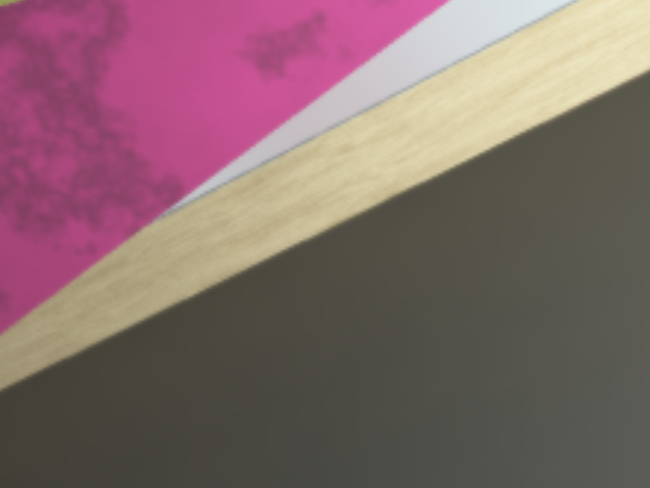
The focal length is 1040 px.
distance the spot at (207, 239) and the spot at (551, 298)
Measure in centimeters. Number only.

53

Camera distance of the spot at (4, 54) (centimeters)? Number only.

43.2

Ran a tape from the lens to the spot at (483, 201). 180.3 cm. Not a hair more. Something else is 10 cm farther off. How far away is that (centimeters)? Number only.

190.3

